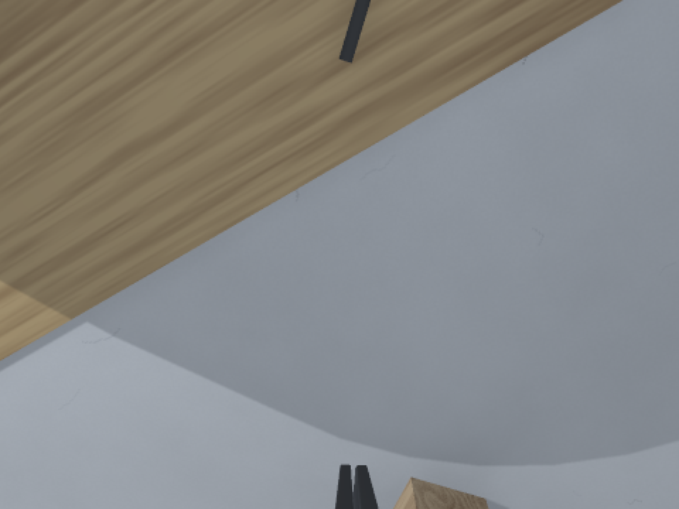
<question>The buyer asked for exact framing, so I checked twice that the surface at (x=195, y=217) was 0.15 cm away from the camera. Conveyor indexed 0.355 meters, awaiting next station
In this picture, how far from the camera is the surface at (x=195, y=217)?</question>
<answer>That 0.15 cm doesn't fit this picture. I'd estimate 0.15 meters.</answer>
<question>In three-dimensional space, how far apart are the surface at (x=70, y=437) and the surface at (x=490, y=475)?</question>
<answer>0.135 meters.</answer>
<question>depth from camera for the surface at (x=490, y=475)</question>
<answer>0.189 meters.</answer>
